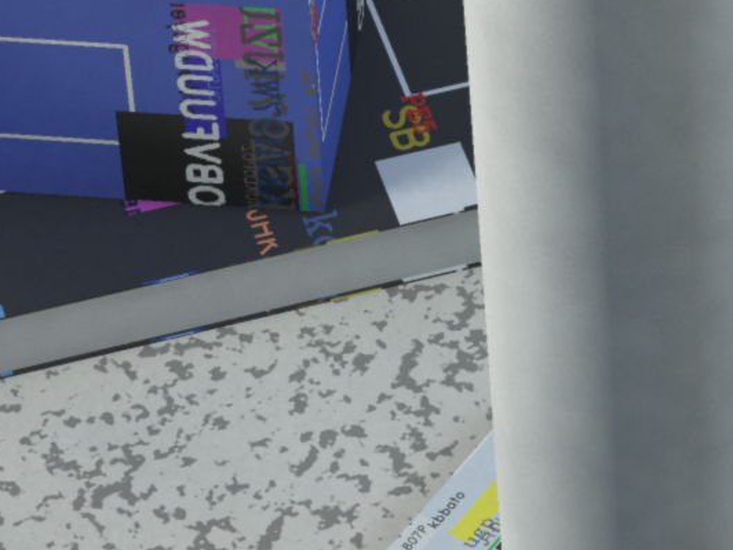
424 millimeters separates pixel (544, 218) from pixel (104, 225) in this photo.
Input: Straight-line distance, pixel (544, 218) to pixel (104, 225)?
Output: 424 millimeters
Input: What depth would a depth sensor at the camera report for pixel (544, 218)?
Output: 752 millimeters
